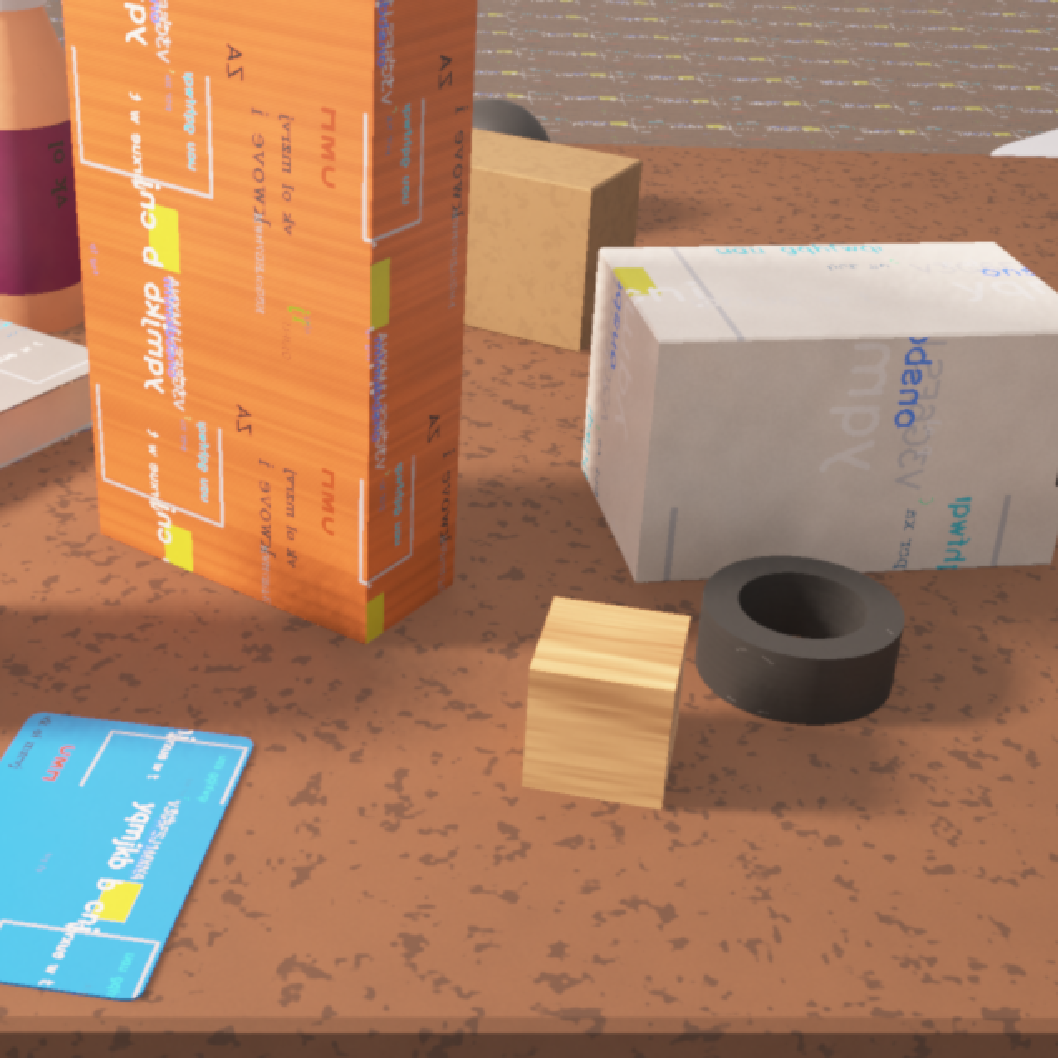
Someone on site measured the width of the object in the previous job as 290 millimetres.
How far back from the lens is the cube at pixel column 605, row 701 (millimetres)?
Approx. 372 millimetres.
